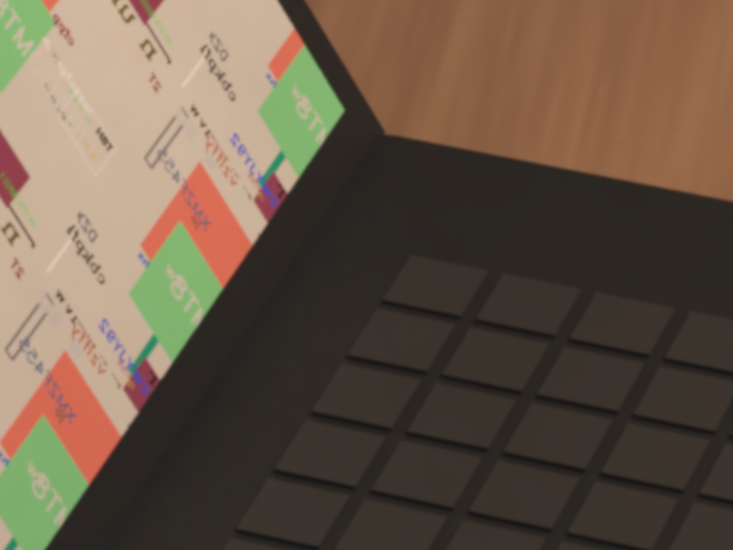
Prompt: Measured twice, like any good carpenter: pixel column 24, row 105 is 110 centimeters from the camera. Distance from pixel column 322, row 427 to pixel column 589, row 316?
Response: 6.7 centimeters

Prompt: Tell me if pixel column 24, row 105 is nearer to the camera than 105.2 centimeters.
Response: no

